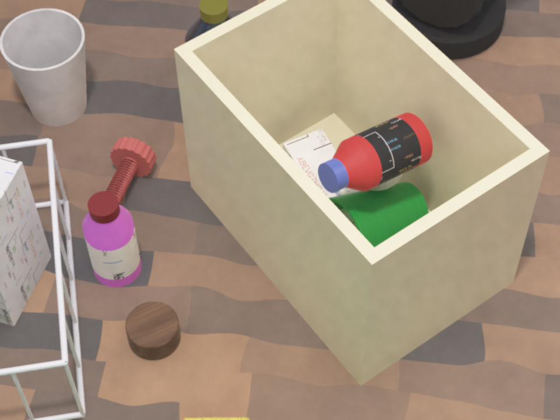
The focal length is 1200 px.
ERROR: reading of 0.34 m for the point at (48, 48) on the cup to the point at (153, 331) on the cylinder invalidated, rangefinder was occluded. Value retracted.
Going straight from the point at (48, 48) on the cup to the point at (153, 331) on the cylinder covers 0.38 m.
